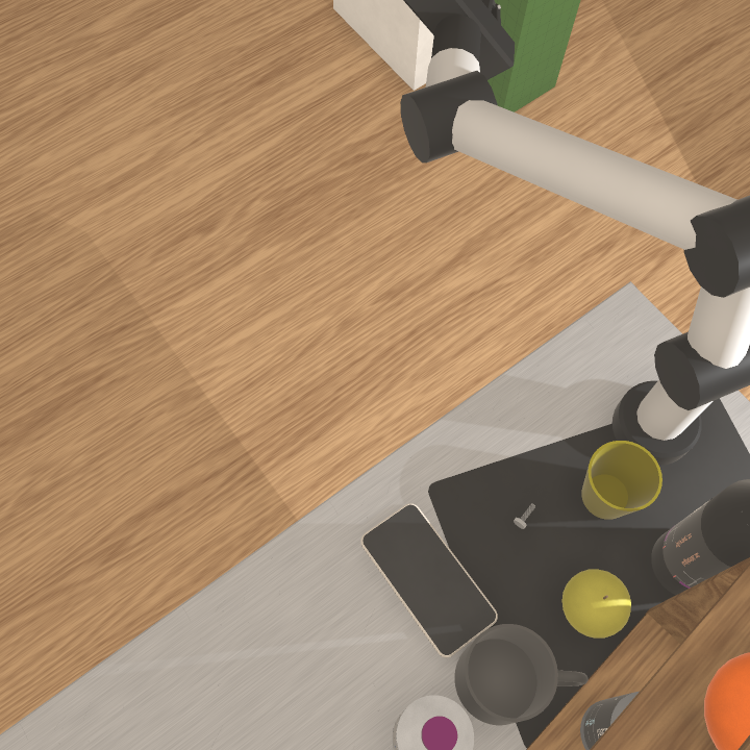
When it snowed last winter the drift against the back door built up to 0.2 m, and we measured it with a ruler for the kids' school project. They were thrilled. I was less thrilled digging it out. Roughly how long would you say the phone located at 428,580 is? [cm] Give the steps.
Depth ≈ 93.7 cm
Endpoints: (383, 520), (472, 639)
Apparent span = √((472 - 383)² + (639 - 520)²) = 149 px
Focal length ≈ 880 px
Physical span = depth × apparent span / focal length = 93.7 × 149 / 880 = 15.9 cm
